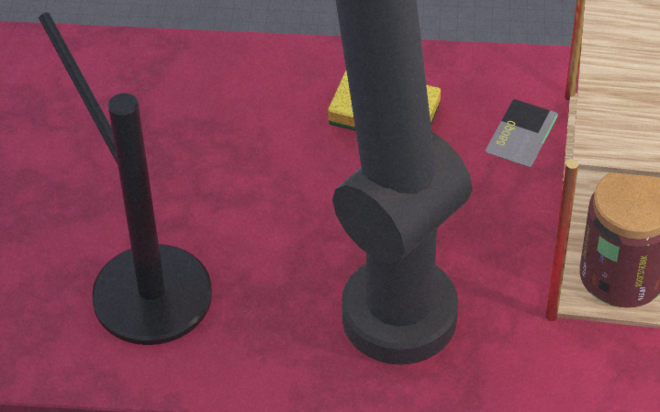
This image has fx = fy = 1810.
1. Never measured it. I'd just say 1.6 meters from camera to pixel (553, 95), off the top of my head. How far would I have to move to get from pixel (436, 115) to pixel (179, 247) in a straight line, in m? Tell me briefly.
0.33 meters
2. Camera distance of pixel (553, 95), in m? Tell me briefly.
2.02 meters or so.
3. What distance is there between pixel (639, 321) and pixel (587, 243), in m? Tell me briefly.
approx 0.1 meters
